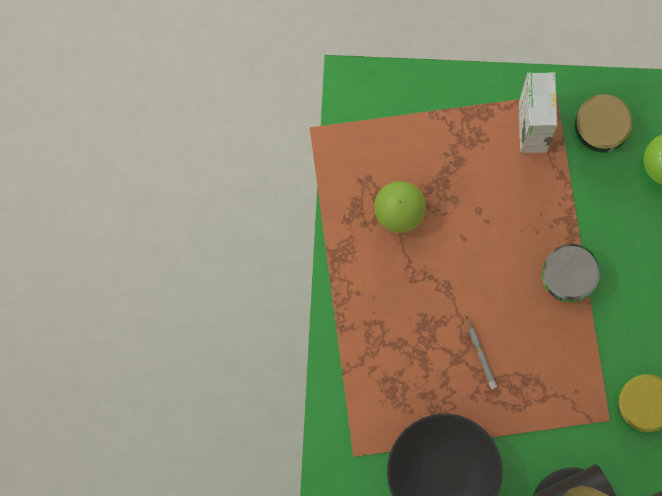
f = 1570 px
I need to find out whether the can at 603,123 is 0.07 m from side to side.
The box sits 2.24 m from the camera.
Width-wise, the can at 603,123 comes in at 0.08 m.
